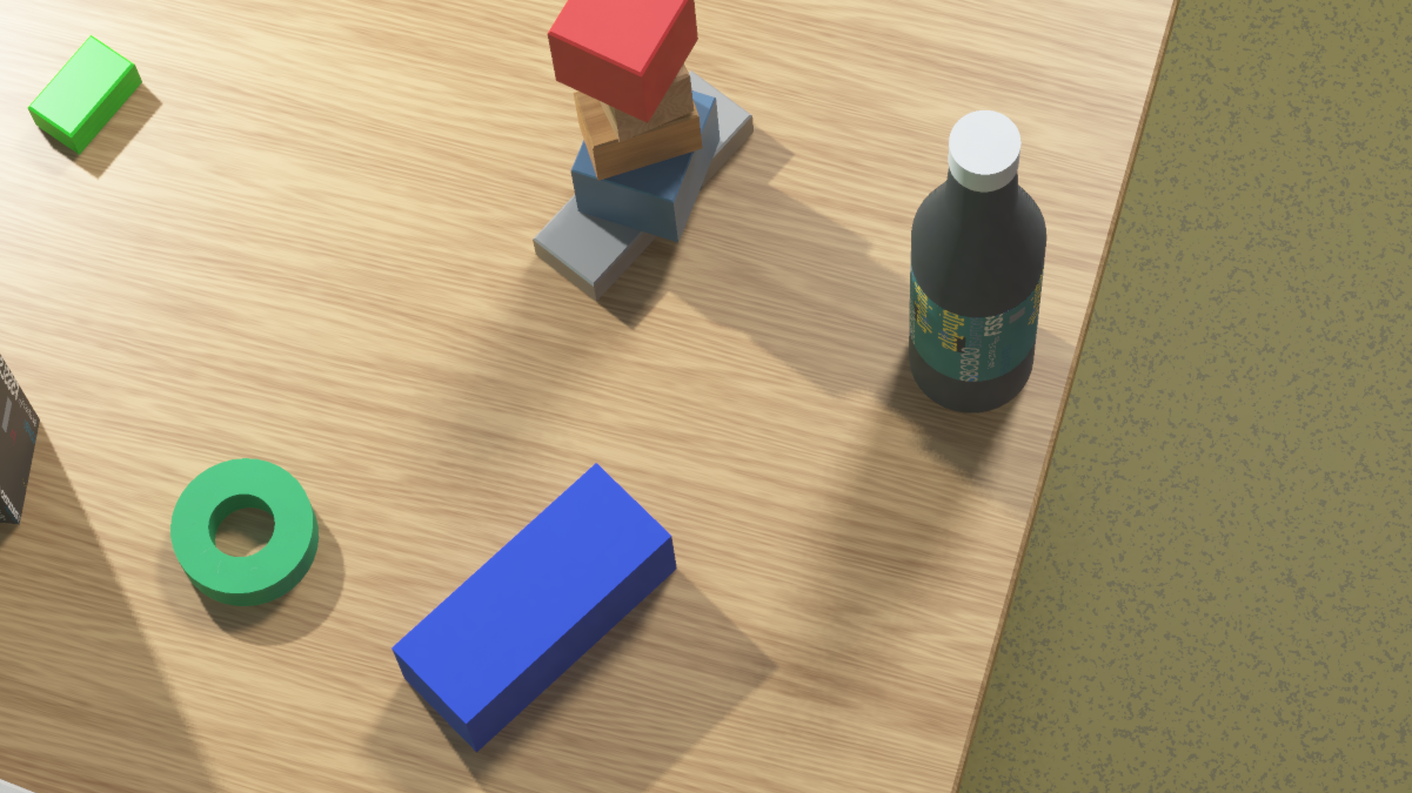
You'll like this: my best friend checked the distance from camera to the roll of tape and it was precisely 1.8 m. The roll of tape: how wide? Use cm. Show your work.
Distance: about 180.0 cm (your figure)
Edge pixels: (180, 564), (308, 500)
Size in the image = sqrt((308 - 180)^2 + (564 - 500)^2) = 143 px
Focal length: about 3490 px
Real size = distance * size in the image / focal length = 180.0 * 143 / 3490 = 7.4 cm
